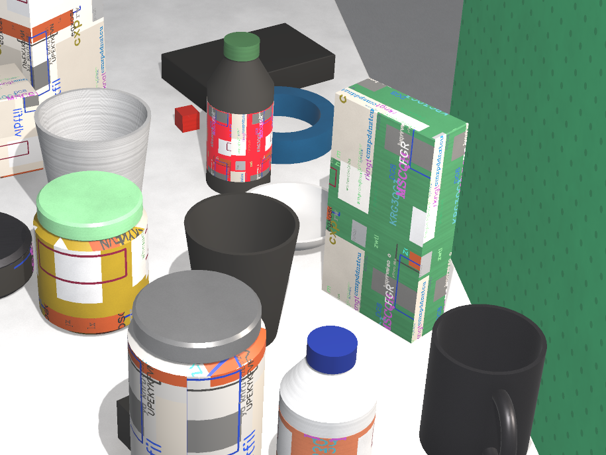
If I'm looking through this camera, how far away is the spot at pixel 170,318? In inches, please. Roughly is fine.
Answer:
roughly 30 in
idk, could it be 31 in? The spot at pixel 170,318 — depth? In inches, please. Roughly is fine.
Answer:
roughly 30 in
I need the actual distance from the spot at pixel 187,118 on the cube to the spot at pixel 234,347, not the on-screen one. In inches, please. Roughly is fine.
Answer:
roughly 20 in
